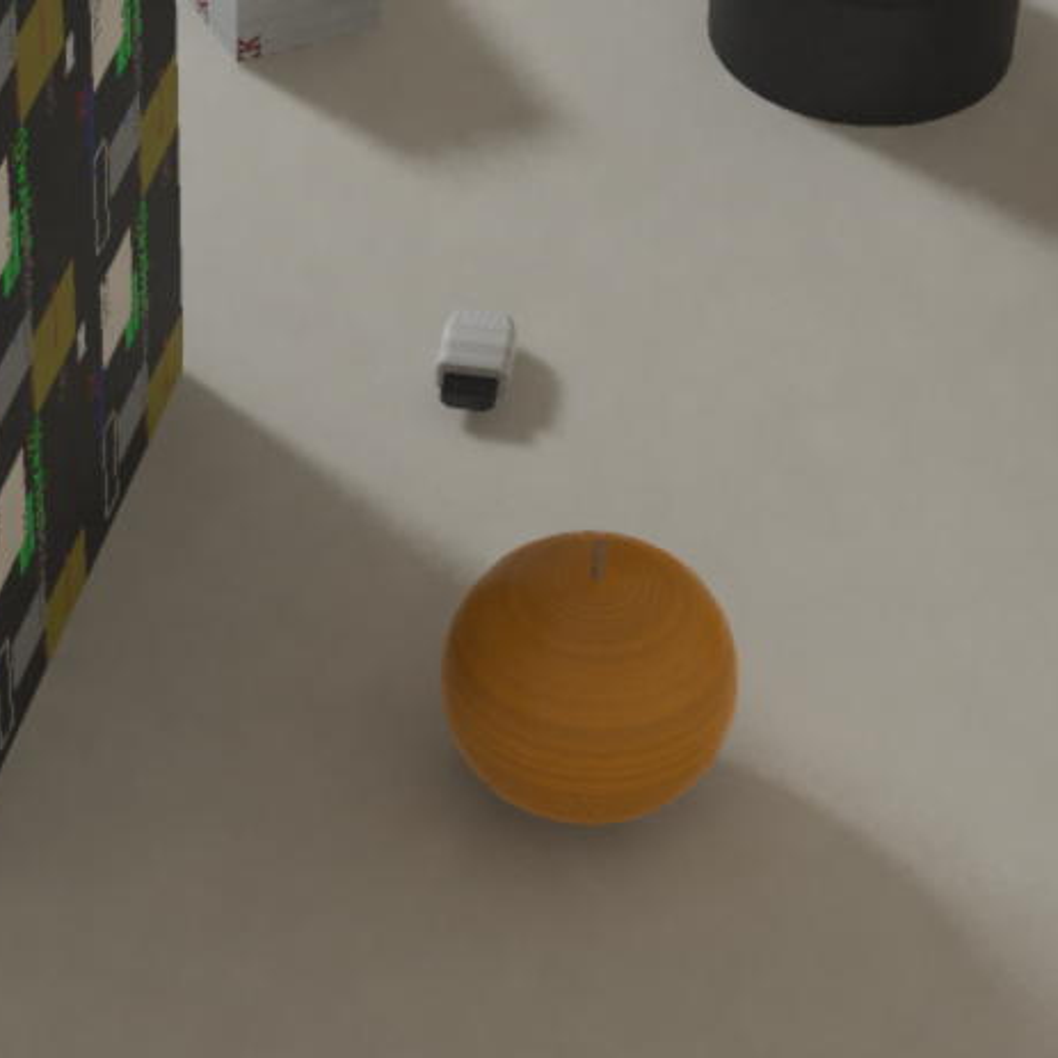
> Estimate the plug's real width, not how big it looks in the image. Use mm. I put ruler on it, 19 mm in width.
19 mm
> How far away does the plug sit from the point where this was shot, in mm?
1115 mm
